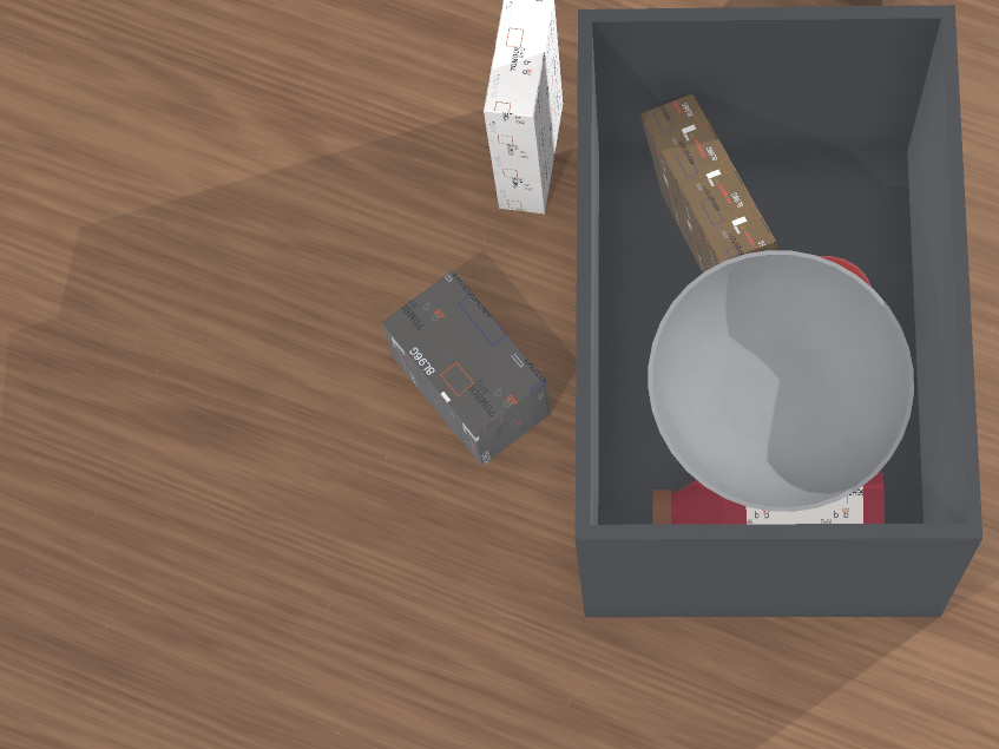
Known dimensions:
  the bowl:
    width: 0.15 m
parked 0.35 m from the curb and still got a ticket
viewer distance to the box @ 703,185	1.35 m
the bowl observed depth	1.31 m
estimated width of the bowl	0.15 m
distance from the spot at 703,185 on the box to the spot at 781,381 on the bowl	0.13 m
